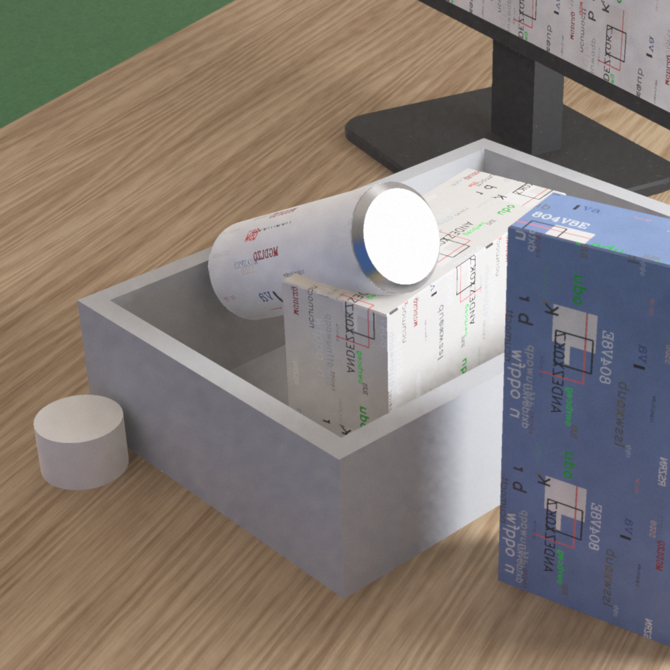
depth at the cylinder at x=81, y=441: 72.9 cm.
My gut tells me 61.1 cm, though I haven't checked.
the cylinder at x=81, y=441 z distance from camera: 72.9 cm.
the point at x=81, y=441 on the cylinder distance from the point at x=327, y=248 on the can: 15.6 cm.
